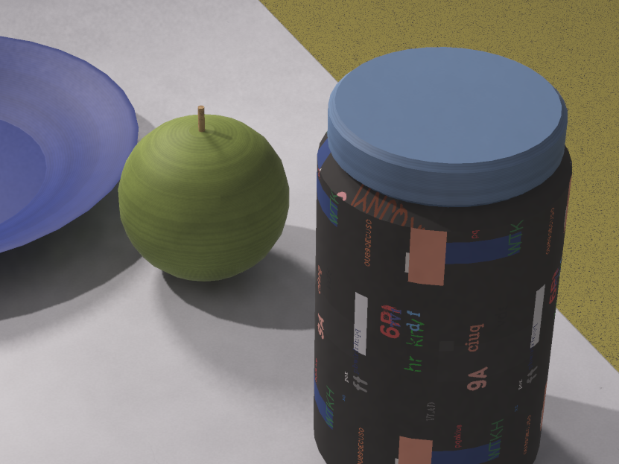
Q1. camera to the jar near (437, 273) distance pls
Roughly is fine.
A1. 19 inches

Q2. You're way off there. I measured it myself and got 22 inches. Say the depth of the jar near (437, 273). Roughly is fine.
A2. 22 inches

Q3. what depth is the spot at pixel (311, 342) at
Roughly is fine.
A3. 28 inches

